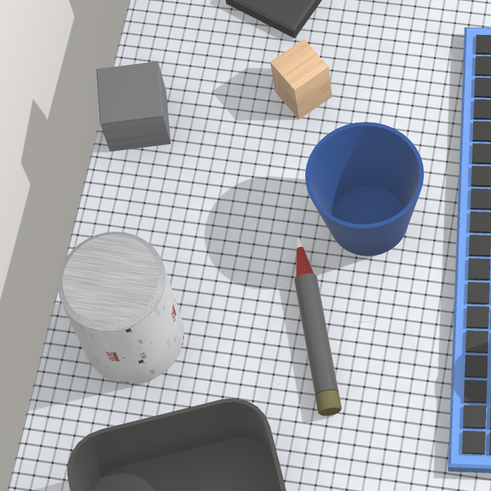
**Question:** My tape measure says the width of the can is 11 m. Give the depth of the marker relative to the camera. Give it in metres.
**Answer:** 1.38 m

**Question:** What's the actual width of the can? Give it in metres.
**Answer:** That 11 m doesn't fit this picture. I'd estimate 0.07 m.

